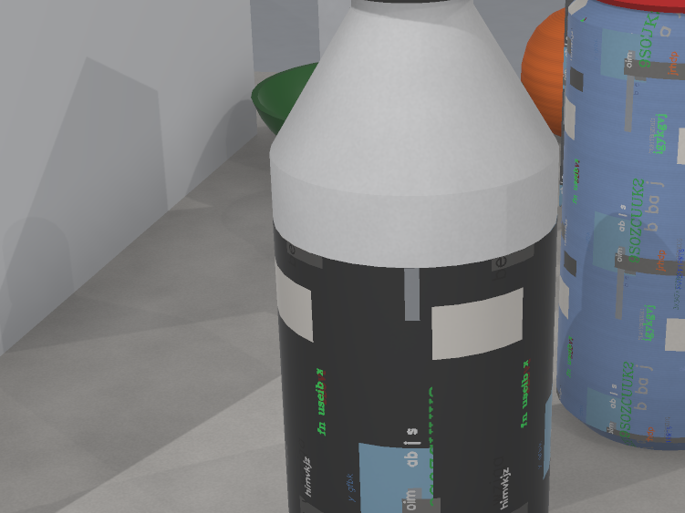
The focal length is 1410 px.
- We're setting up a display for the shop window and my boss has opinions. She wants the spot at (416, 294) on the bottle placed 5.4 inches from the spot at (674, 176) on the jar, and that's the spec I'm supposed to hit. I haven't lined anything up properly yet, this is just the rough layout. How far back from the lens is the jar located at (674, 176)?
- About 14.3 inches
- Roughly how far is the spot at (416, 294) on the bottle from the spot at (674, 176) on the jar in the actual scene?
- About 4.1 inches
